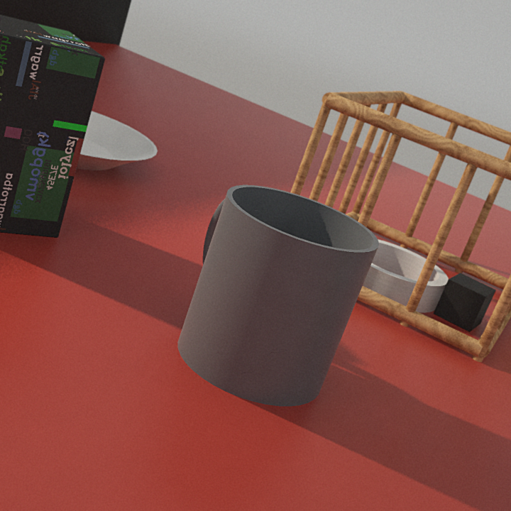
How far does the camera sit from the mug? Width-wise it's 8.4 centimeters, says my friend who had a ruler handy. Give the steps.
Real size: about 8.4 cm (given)
Edges: (202, 268), (346, 326)
Size in pixels = sqrt((346 - 202)^2 + (326 - 268)^2) = 155 px
Focal length: about 850 px
Depth = focal length * real size / size in pixels = 850 * 8.4 / 155 = 46.1 cm
